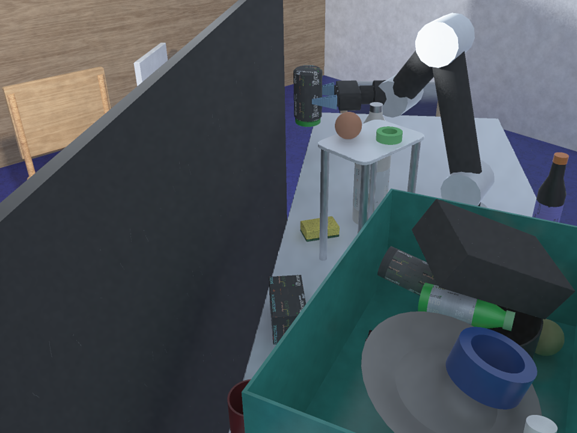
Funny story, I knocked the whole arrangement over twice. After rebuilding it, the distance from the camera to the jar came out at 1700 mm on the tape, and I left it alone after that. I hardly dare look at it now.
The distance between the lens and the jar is 1700 mm.
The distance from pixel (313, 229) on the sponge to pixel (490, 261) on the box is 667 mm.
